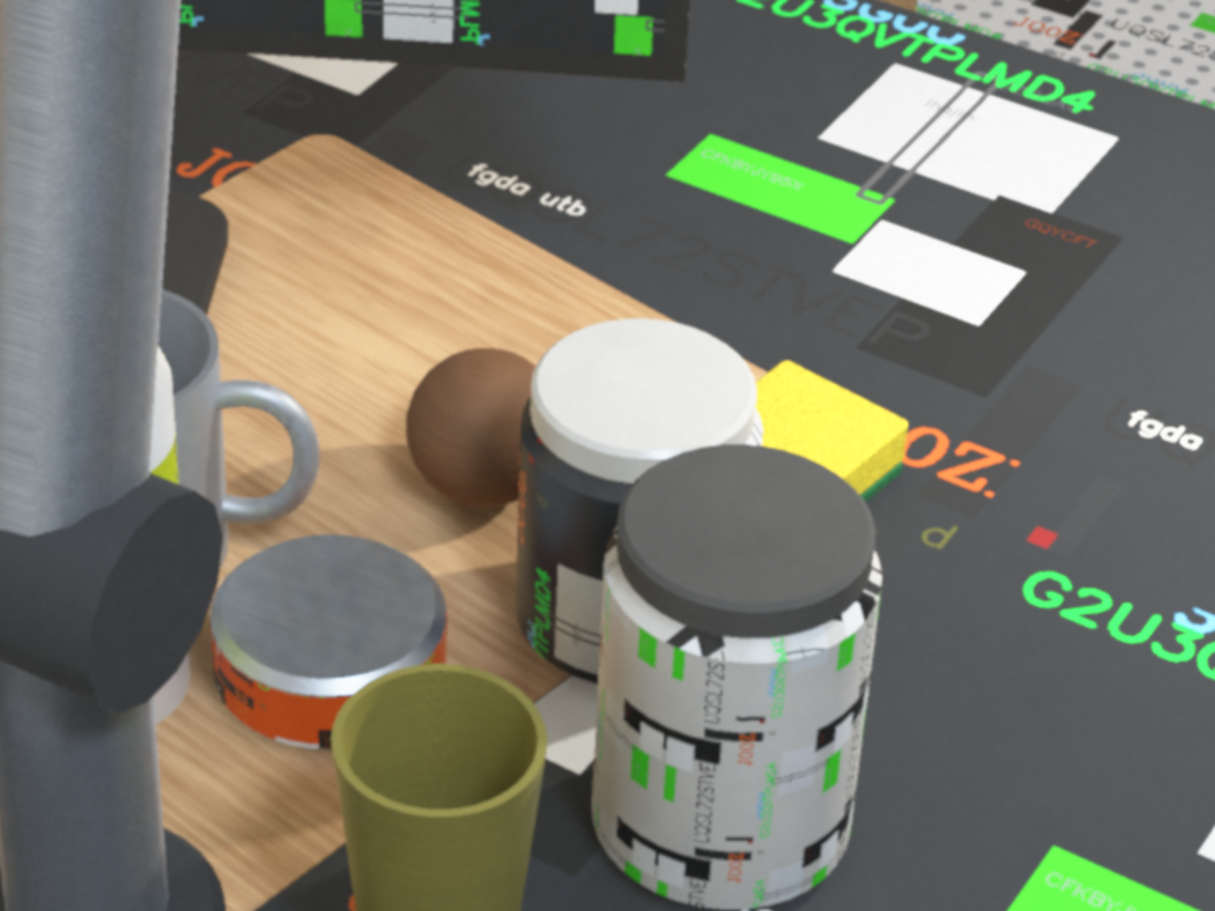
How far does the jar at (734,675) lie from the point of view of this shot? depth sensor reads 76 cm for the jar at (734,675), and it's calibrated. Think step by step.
Depth = 76.0 cm (your figure)
So the depth is 76.0 cm.
